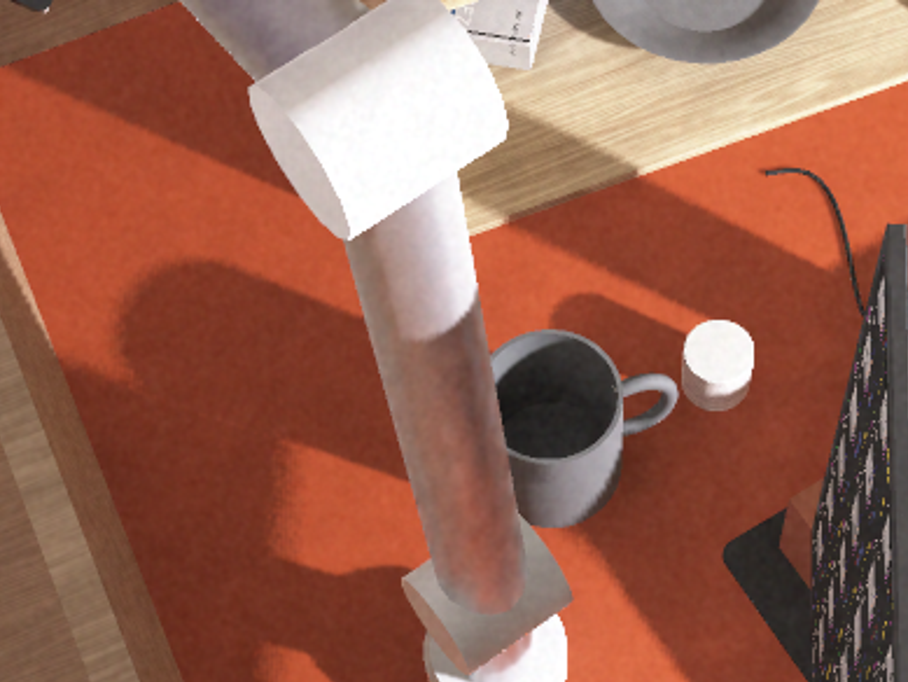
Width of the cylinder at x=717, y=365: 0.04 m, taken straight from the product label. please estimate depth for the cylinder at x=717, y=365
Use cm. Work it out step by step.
True size = 4.0 cm (from the question)
Opposite edges: (682, 365), (750, 365)
Size in pixels = 750 − 682 = 68 px
Focal length ≈ 2140 px
Depth = focal length × true size / size in pixels = 2140 × 4.0 / 68 = 125.9 cm
